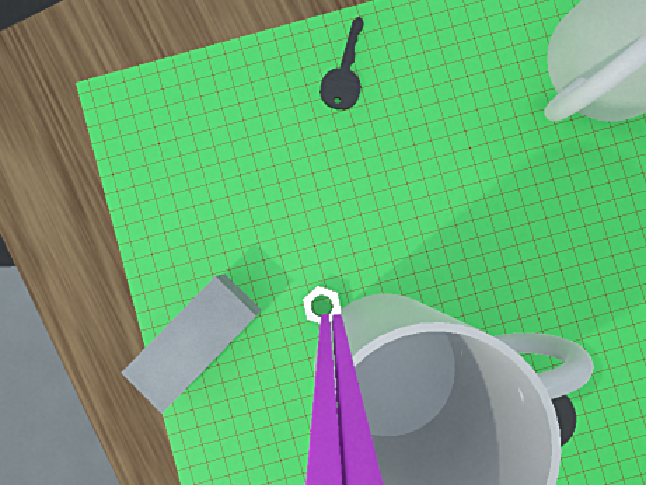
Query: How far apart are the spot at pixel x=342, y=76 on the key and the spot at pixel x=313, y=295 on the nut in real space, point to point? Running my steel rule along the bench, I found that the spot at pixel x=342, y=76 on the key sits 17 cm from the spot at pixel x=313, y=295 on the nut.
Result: Straight line: 17 cm.
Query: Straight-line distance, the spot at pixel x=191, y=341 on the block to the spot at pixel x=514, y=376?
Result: 20.6 cm
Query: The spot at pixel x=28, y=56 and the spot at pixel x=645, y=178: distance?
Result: Straight line: 49.4 cm.
